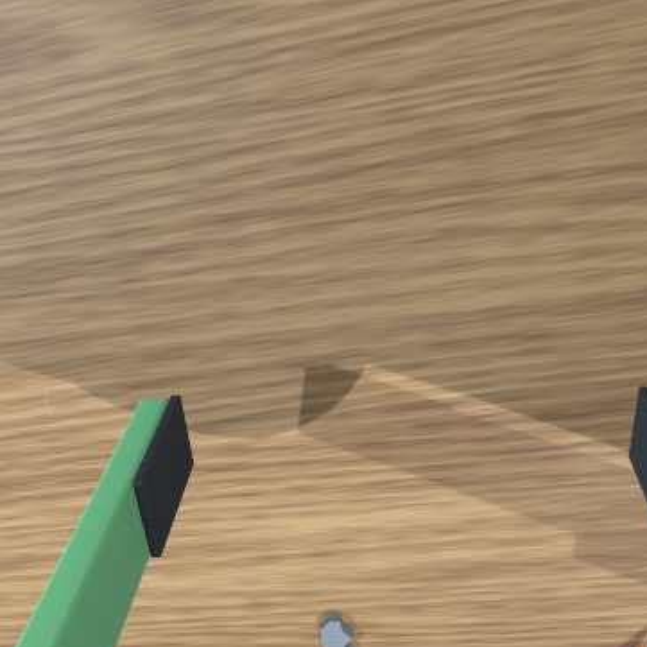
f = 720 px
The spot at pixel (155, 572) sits 20.7 cm from the camera.
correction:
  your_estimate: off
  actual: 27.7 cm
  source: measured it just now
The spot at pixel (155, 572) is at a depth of 27.7 cm.
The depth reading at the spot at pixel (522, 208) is 19.7 cm.
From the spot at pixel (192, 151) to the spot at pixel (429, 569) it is 15.8 cm.
